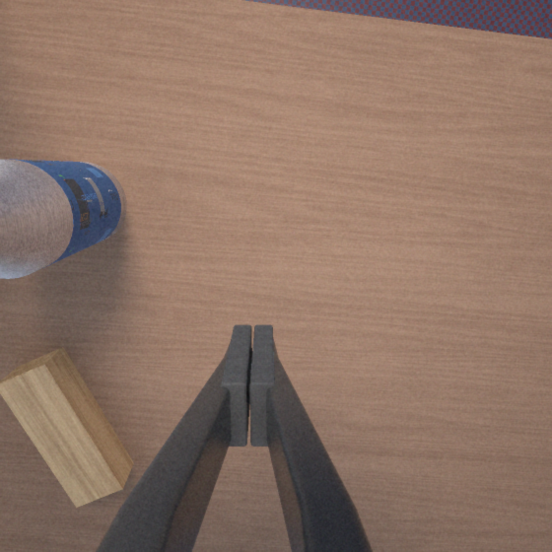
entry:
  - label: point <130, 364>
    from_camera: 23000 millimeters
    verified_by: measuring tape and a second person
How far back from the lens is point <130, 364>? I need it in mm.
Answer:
About 378 millimeters, going by the photo. Is 23000 millimeters a typo?
